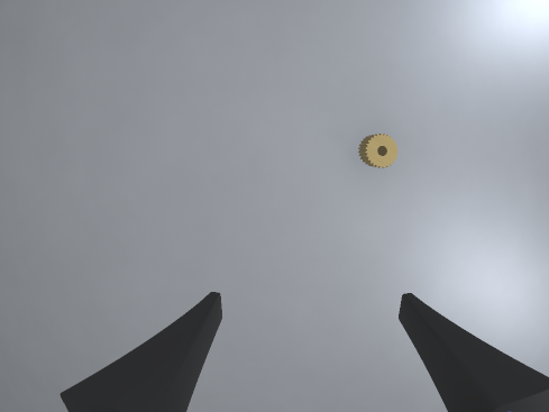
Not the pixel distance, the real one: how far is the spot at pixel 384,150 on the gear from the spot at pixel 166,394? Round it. 16 centimeters.
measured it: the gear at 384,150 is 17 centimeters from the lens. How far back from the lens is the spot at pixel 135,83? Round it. 18 centimeters.
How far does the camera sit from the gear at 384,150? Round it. 17 centimeters.
